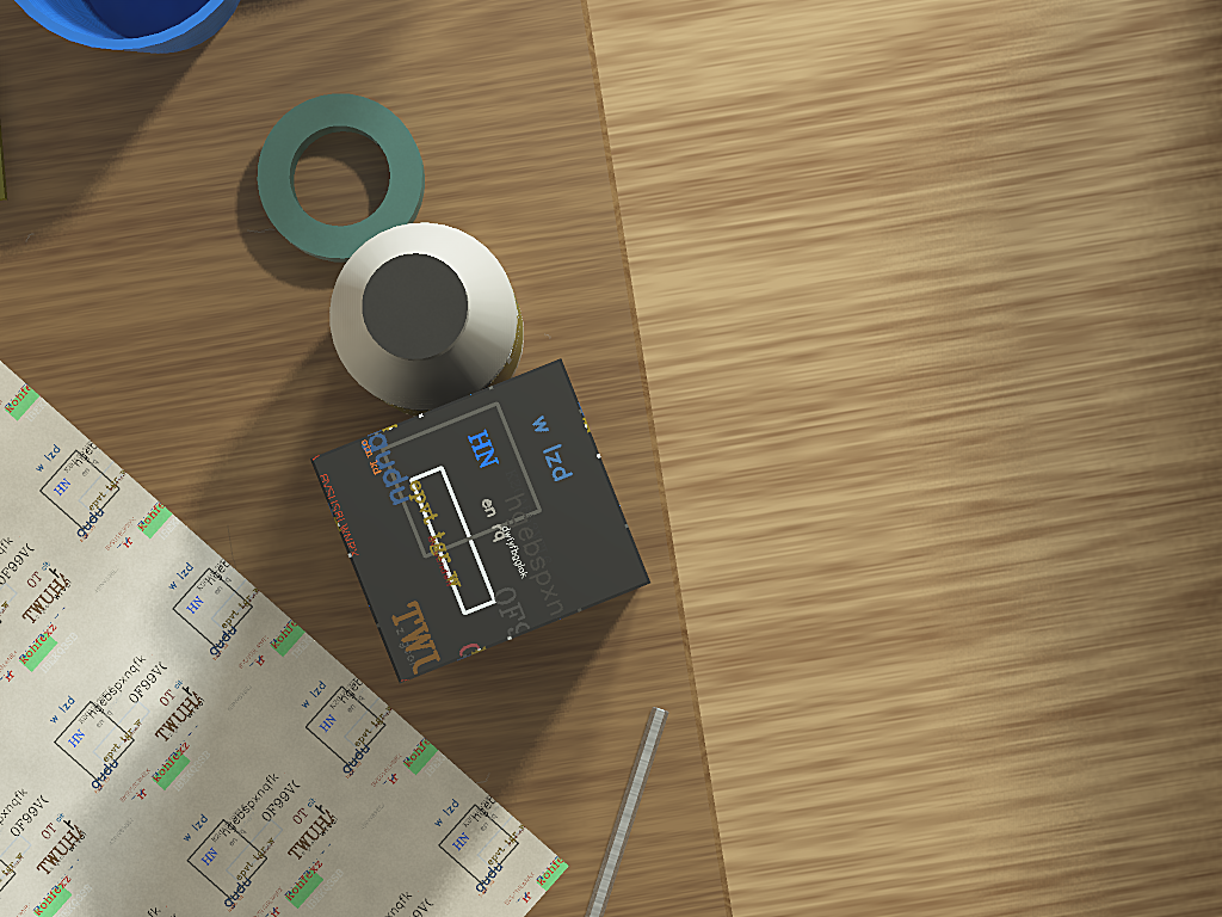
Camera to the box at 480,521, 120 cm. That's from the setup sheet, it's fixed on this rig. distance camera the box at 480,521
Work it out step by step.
Distance from the camera: about 120.0 cm (as stated)
No estimate is needed, so the answer is 120.0 cm.
